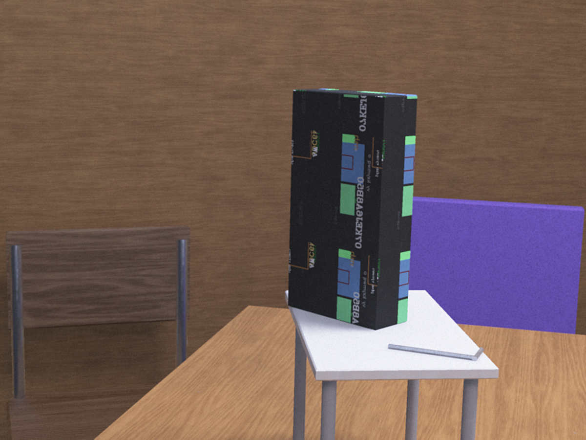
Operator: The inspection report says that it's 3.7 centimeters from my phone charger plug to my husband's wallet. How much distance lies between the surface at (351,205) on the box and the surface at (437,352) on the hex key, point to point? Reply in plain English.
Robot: Straight line: 12.9 centimeters.
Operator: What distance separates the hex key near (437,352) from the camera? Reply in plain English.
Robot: 69.1 centimeters from the camera.
